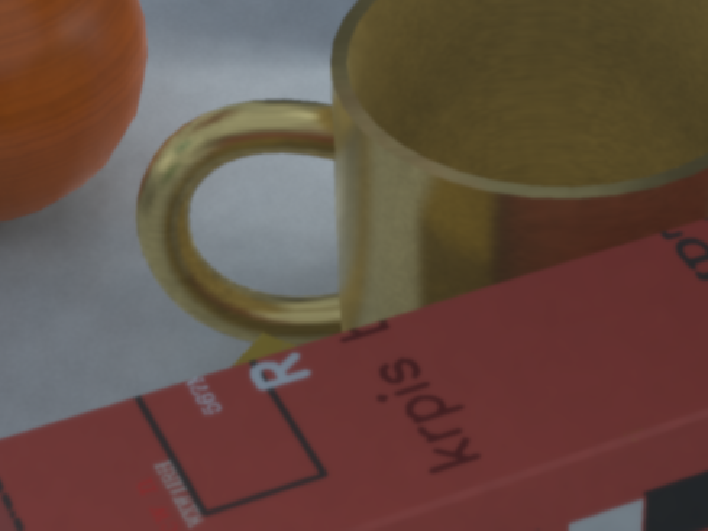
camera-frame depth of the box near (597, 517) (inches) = 15.4
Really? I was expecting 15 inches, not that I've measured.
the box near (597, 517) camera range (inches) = 15.4
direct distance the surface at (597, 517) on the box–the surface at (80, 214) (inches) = 8.2
